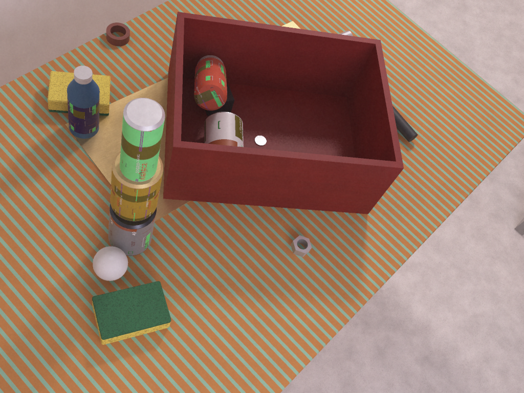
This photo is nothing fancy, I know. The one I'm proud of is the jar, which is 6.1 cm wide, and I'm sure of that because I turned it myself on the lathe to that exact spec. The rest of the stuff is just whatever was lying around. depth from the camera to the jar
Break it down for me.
Real size ≈ 6.1 cm (from the question)
Opposite edges: (194, 82), (226, 82)
Size in the image = 226 - 194 = 32 px
Focal length ≈ 630 px
Distance = focal length * real size / size in the image = 630 * 6.1 / 32 = 120.1 cm
